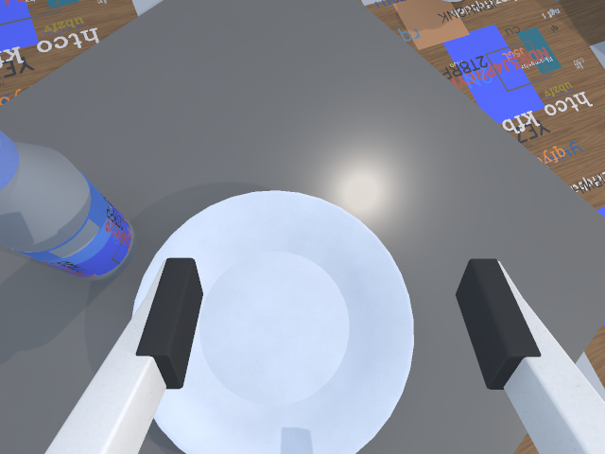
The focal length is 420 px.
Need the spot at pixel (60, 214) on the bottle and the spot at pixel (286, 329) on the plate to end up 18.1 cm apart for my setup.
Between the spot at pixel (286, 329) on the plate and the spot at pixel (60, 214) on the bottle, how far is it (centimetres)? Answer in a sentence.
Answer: That's roughly 16.2 cm.
